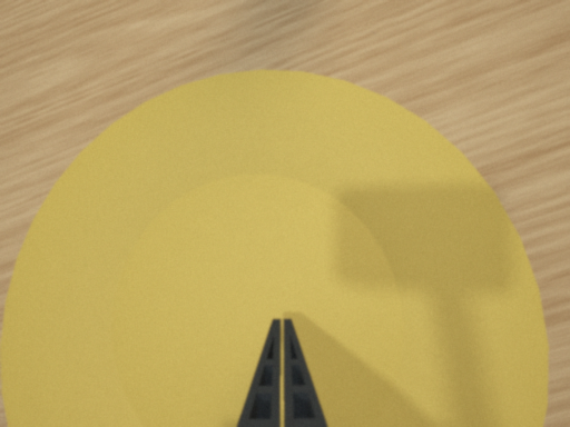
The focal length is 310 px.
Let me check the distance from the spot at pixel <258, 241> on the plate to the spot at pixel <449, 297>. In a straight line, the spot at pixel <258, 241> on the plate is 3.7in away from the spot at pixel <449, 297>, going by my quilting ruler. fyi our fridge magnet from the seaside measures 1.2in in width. 3.7in.
